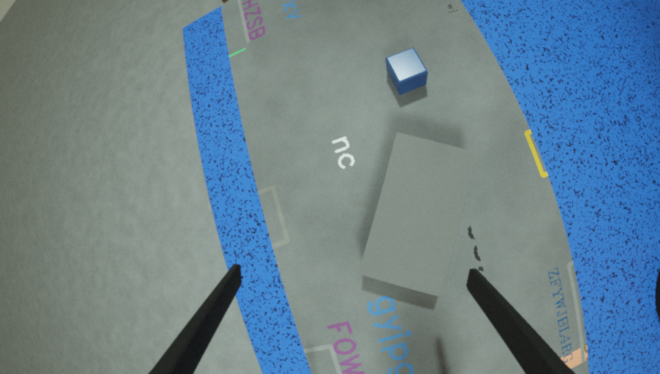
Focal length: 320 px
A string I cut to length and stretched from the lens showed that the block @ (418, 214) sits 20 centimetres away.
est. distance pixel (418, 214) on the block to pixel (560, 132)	14.8 centimetres
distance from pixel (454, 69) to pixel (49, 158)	211.6 centimetres
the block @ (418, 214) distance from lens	20 centimetres
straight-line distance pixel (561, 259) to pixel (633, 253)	8.5 centimetres
